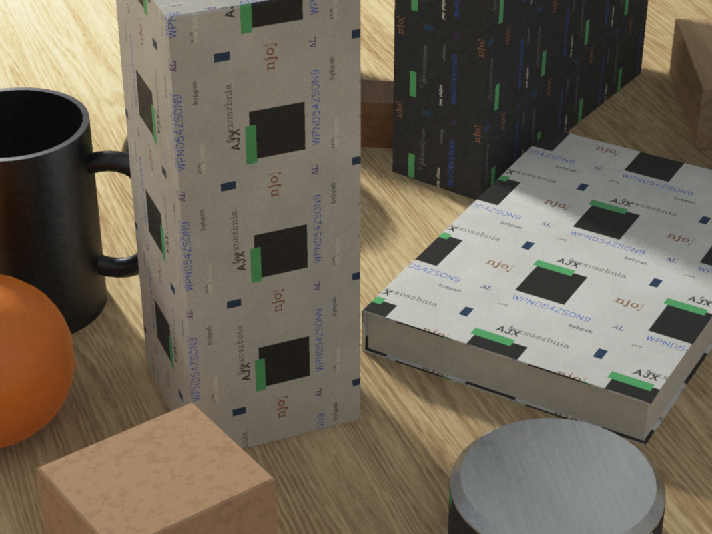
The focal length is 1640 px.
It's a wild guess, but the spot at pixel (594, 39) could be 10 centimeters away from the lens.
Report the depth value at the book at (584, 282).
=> The depth is 78.7 centimeters.
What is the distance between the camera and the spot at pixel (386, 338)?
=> Around 77.2 centimeters.
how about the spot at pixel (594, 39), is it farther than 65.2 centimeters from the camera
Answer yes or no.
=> yes
